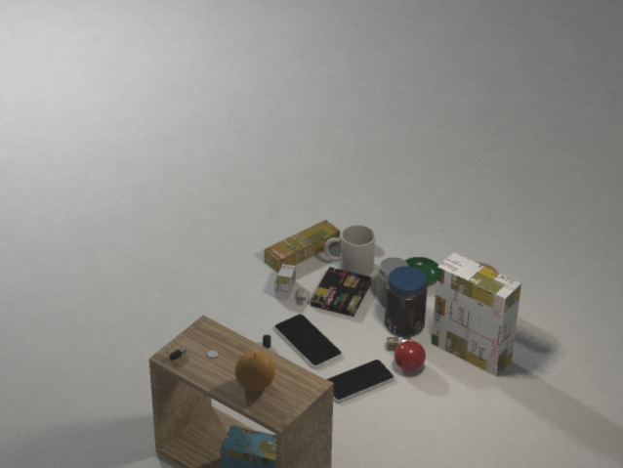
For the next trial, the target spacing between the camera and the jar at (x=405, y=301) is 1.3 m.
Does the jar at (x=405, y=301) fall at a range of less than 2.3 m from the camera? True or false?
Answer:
false
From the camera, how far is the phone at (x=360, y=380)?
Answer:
roughly 3.11 m
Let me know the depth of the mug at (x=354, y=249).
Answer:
roughly 3.34 m
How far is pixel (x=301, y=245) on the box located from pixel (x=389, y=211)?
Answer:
roughly 0.28 m
